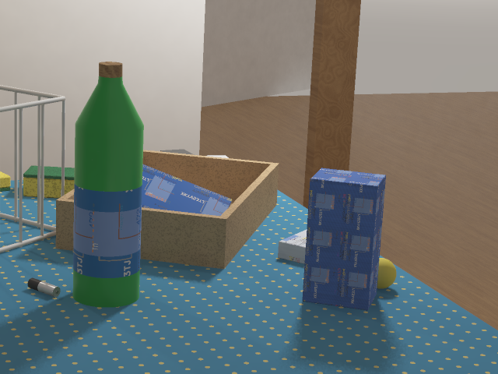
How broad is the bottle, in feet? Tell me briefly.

Probably around 0.3 ft.

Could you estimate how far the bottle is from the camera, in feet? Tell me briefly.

The camera is 4.8 ft from the bottle.

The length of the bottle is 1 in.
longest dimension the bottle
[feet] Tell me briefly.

I think there's been a mix-up: it looks like 1 ft, not 1 in.

